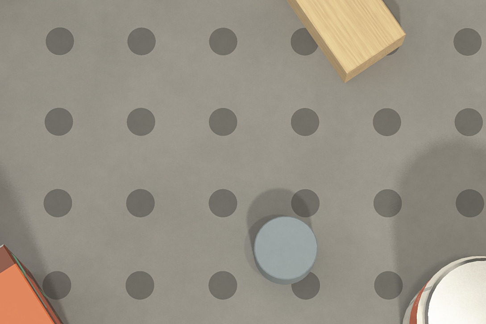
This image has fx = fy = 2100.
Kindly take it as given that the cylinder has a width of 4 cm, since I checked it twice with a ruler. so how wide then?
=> 4 cm
